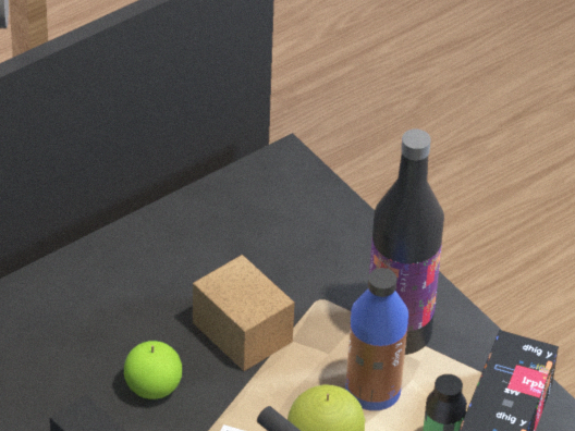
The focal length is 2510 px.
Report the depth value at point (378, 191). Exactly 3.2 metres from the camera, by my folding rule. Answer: 3.2 metres
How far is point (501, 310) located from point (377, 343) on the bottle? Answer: 1.01 metres
